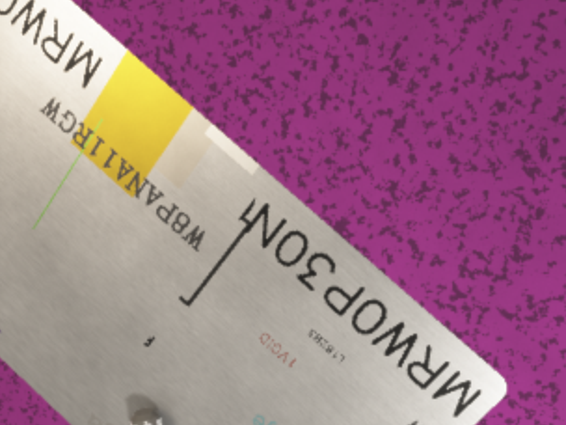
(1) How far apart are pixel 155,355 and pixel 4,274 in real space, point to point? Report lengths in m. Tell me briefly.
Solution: Approximately 0.113 m.
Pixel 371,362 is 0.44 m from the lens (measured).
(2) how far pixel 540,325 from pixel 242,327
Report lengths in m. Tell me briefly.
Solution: Straight line: 0.173 m.
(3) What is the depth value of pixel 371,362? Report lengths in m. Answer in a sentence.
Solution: That's 0.44 m.
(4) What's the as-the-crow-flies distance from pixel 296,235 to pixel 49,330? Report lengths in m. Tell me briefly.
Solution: Straight line: 0.191 m.
